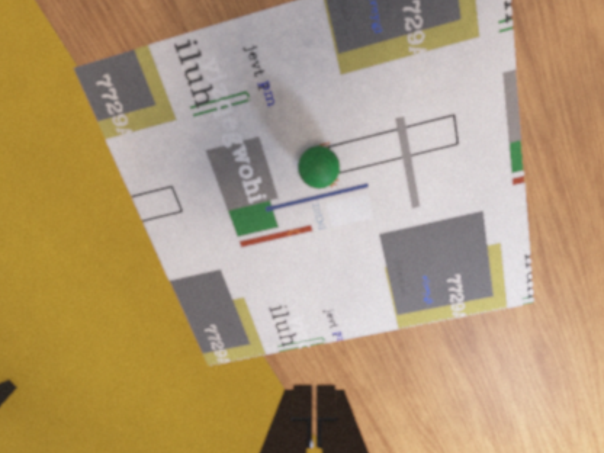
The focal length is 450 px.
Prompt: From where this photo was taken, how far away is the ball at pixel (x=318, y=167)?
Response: In camera coordinates, the ball at pixel (x=318, y=167) has a depth of 39.9 centimeters.

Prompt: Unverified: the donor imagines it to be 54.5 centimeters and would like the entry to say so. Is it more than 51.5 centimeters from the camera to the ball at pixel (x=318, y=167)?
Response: Nope.

